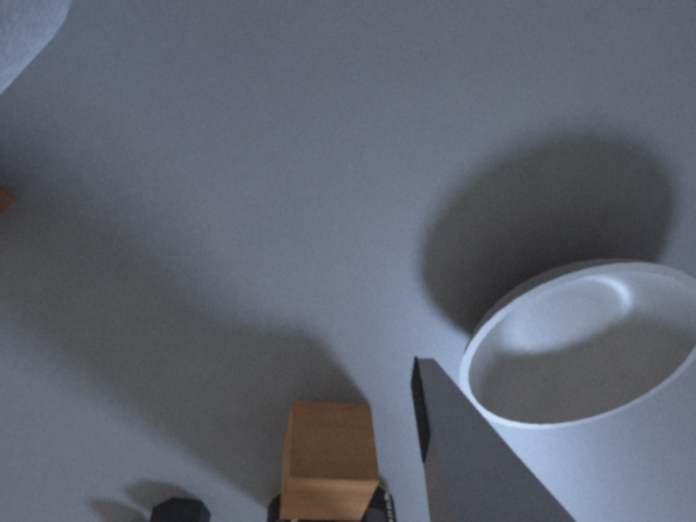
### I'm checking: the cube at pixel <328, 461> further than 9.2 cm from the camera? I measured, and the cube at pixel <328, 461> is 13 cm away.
yes

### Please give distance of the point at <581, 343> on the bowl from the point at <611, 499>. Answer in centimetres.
The straight-line distance between the point at <581, 343> on the bowl and the point at <611, 499> is 12.1 cm.

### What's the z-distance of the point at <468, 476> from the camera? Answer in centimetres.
The point at <468, 476> sits 5.5 cm from the camera.

